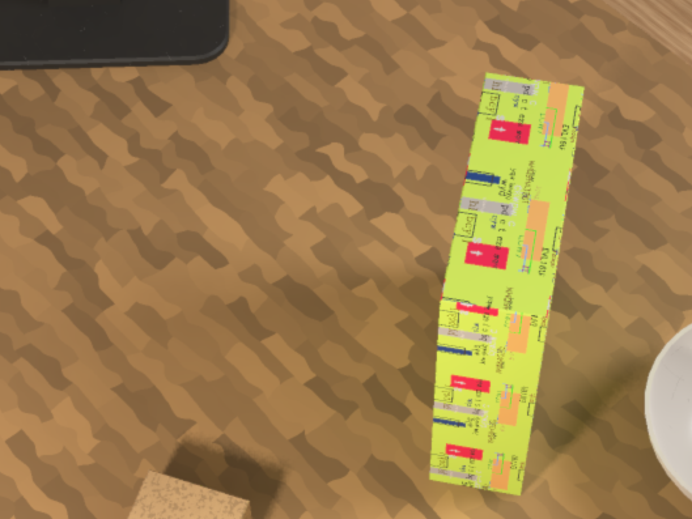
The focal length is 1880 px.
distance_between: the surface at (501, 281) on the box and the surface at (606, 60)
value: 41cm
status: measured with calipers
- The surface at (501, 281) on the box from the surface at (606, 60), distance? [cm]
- 41 cm.
